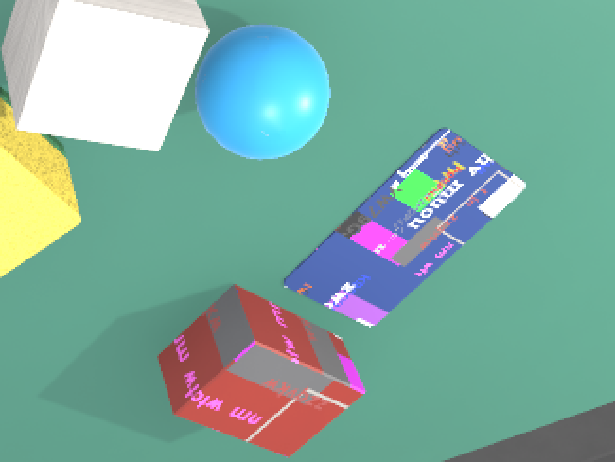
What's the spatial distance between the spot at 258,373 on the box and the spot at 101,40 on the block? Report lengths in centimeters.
16.2 cm
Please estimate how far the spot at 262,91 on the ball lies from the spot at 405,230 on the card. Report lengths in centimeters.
12.6 cm
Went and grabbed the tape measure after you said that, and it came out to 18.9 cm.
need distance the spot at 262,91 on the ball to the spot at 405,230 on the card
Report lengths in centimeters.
18.9 cm
